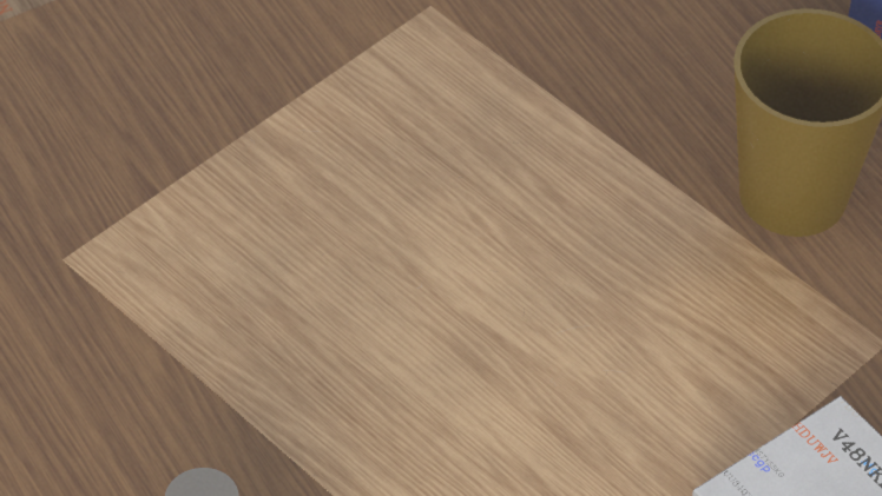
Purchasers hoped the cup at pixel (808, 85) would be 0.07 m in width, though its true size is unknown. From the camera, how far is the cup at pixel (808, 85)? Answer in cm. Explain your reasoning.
True size ≈ 7.0 cm
Opposite edges: (737, 122), (879, 122)
Apparent size = 879 - 737 = 142 px
Focal length ≈ 2740 px
Depth = focal length × true size / apparent size = 2740 × 7.0 / 142 = 135.1 cm
